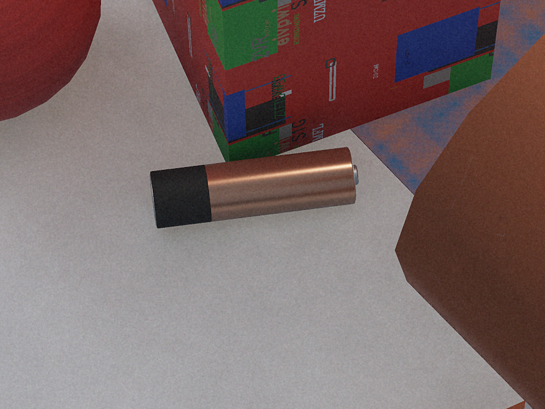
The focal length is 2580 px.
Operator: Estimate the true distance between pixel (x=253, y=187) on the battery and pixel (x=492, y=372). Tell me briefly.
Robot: ~74 mm
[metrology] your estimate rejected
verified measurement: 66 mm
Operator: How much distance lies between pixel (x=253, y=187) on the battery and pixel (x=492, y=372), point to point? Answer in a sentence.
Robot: It comes to 66 mm.
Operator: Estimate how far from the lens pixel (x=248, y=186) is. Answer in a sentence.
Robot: The camera is 566 mm from pixel (x=248, y=186).
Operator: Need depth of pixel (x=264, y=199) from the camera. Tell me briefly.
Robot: Depth: 567 mm.
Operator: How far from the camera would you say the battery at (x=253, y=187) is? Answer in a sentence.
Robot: That's 566 mm.
